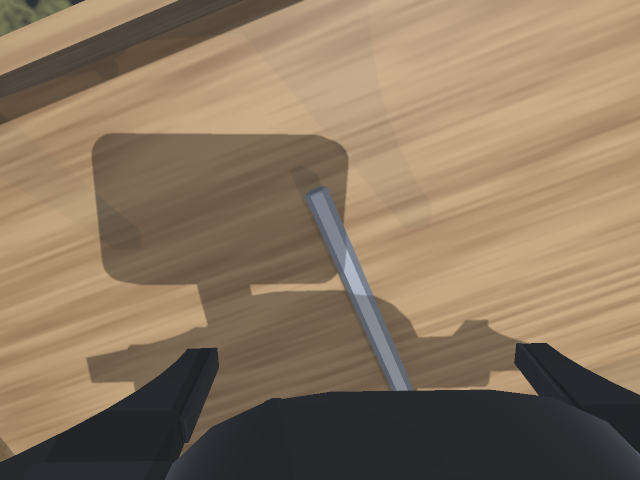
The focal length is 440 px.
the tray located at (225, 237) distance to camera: 12.7 centimeters
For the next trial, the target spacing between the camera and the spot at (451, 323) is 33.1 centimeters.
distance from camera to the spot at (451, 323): 13.9 centimeters
